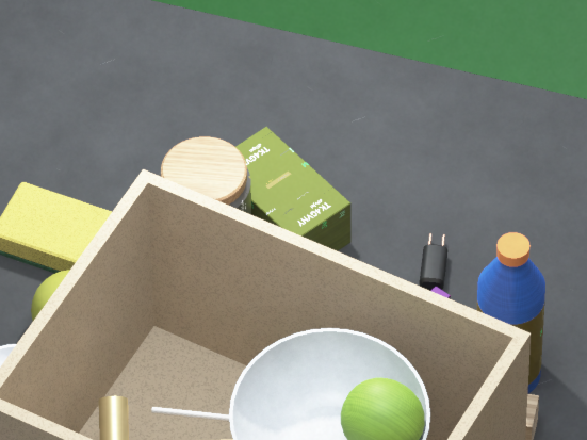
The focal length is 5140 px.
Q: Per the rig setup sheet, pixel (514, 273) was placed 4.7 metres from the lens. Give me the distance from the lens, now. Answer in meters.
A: 4.7 metres
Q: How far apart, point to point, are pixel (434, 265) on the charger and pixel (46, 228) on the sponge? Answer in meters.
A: around 0.4 metres
